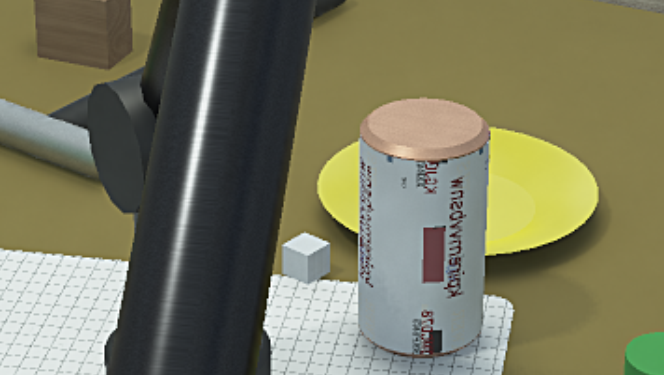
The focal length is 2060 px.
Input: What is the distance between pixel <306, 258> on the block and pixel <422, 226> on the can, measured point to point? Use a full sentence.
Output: A string stretched from pixel <306, 258> on the block to pixel <422, 226> on the can would measure 117 millimetres.
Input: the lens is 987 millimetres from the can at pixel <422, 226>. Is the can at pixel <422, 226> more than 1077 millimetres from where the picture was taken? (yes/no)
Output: No.
